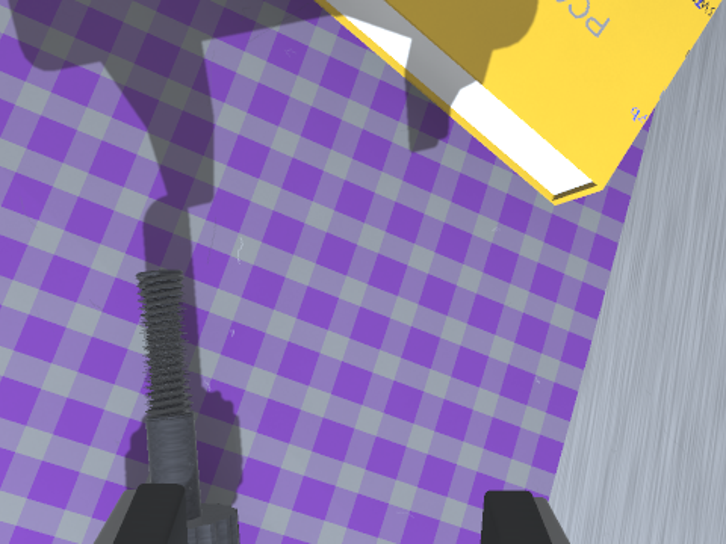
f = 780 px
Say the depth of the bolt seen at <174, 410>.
In camera coordinates, the bolt seen at <174, 410> has a depth of 18.3 centimetres.

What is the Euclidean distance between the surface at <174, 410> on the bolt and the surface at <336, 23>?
A straight line from the surface at <174, 410> on the bolt to the surface at <336, 23> would be 12 centimetres long.

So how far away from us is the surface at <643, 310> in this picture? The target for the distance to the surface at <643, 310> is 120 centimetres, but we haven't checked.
Seen from the camera, the surface at <643, 310> lies at a depth of 25.2 centimetres.

